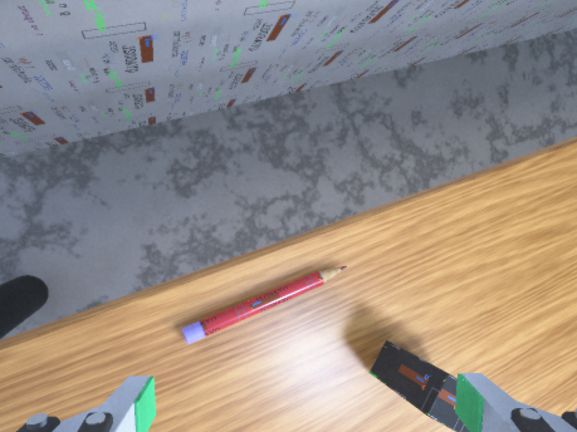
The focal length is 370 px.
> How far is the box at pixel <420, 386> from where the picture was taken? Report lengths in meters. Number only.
0.278
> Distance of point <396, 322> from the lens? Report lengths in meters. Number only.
0.342
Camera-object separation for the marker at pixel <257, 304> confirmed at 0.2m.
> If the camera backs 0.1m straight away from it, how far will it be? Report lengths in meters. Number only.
0.3
